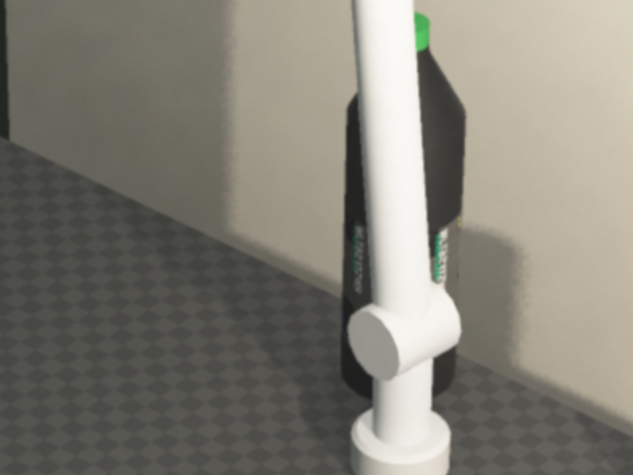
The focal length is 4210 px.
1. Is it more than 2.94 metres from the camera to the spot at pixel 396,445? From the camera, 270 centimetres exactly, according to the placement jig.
No.
